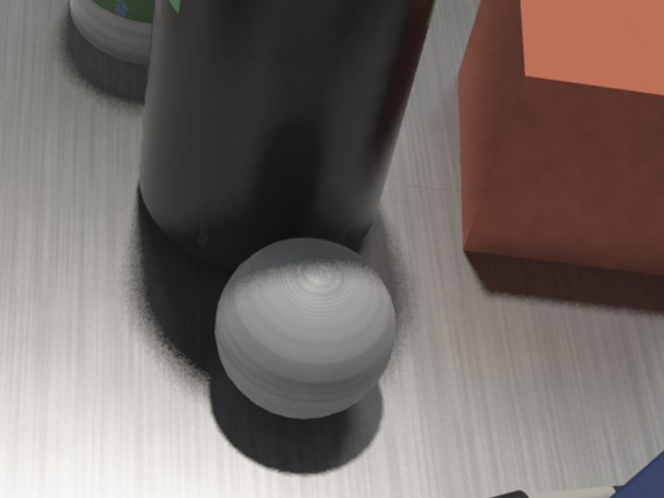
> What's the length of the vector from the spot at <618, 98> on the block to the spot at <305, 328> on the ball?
3.5 inches
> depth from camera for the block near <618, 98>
13.7 inches
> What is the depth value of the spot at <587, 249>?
15.4 inches
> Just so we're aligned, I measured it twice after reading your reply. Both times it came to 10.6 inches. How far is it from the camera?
10.6 inches
